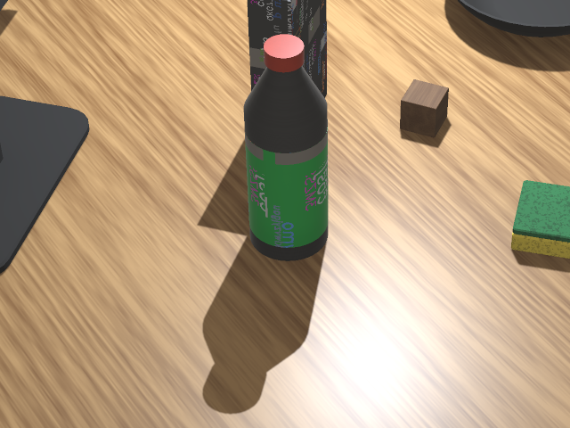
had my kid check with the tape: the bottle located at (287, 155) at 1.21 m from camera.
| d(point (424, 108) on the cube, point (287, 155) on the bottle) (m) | 0.21 |
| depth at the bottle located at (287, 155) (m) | 1.21 |
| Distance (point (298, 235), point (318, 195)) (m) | 0.04 |
